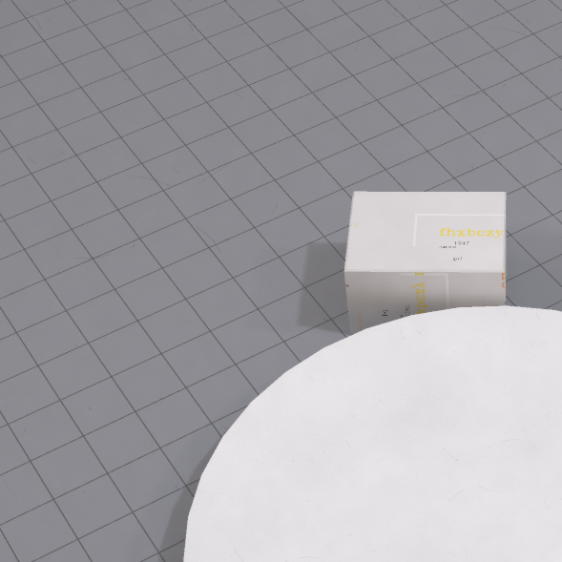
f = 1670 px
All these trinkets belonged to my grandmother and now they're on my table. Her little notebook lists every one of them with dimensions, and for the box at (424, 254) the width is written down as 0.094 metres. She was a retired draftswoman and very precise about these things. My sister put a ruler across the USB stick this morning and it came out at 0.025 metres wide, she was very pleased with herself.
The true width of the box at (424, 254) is 0.094 metres.
